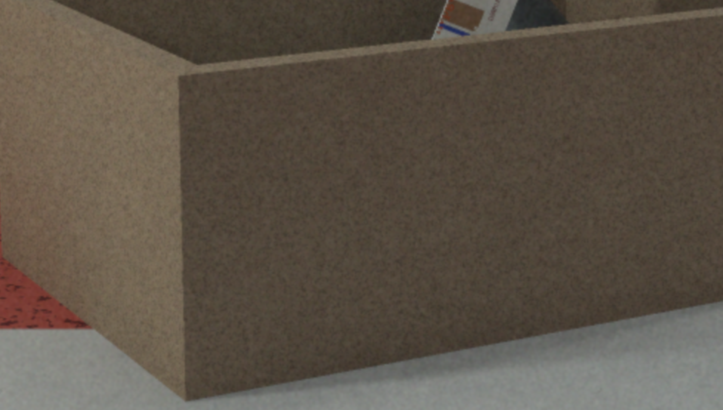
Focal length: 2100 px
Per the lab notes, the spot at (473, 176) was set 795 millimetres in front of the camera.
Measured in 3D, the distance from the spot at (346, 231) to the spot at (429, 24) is 238 millimetres.
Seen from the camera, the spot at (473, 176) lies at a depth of 795 millimetres.
